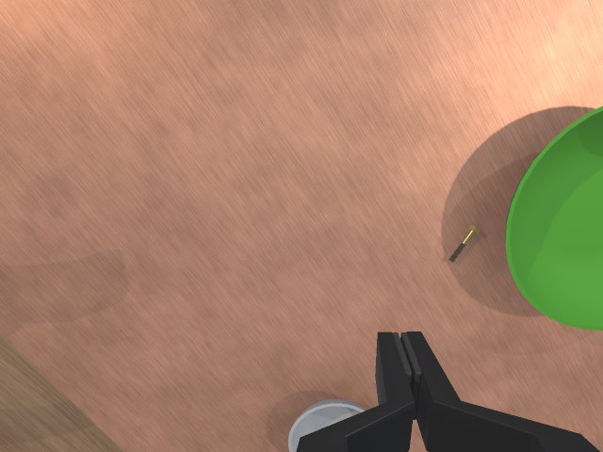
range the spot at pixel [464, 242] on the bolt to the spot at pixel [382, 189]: 3 inches
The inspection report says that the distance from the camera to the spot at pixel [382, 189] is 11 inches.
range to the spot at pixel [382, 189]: 11 inches
